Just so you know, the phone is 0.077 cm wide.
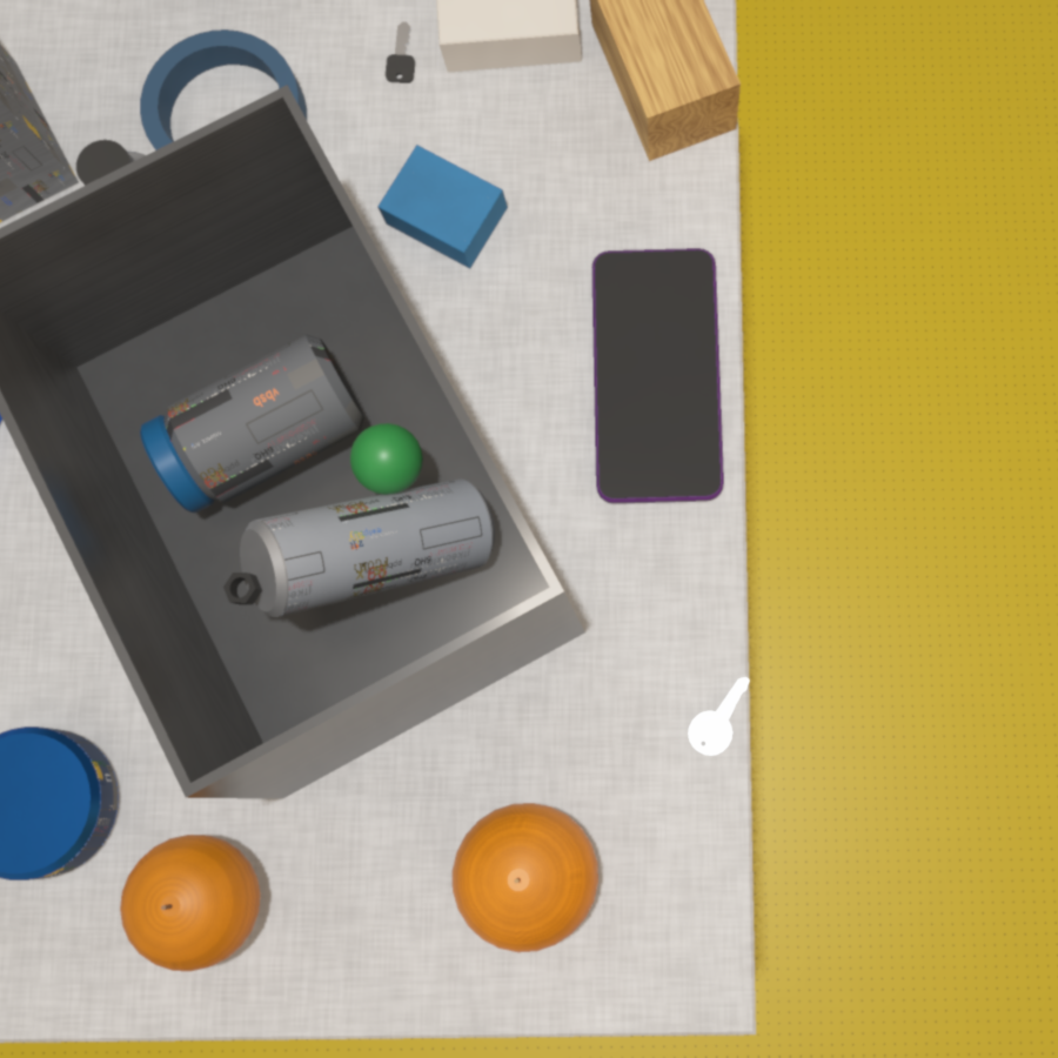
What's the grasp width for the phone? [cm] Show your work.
0.077 cm can't be right, so I'll go by the picture.
Distance ≈ 87.6 cm
Edge pixels: (594, 377), (719, 374)
Size in the image = √((719 − 594)² + (377 − 374)²) = 125 px
Focal length ≈ 1440 px
Physical size = distance × size in the image ÷ focal length = 87.6 × 125 ÷ 1440 = 7.6 cm
